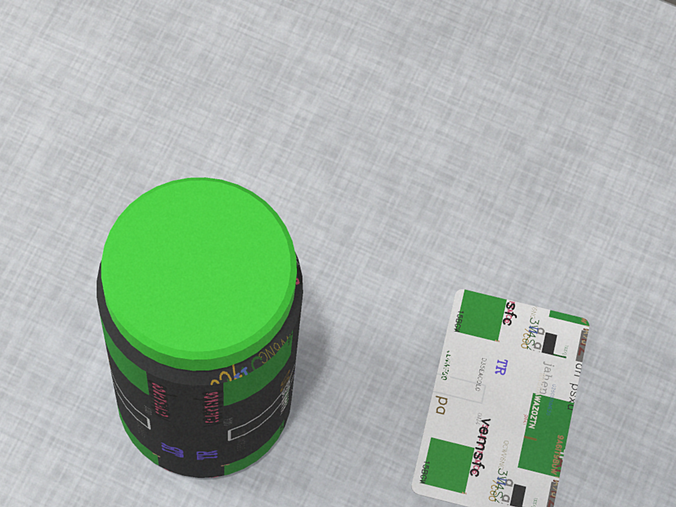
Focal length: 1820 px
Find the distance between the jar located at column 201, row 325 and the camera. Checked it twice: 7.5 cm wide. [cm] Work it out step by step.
Actual size = 7.5 cm (your figure)
Endpoints: (105, 345), (301, 308)
Apparent size = √((301 − 105)² + (345 − 308)²) = 199 px
Depth = focal length × actual size / apparent size = 1820 × 7.5 / 199 = 68.6 cm
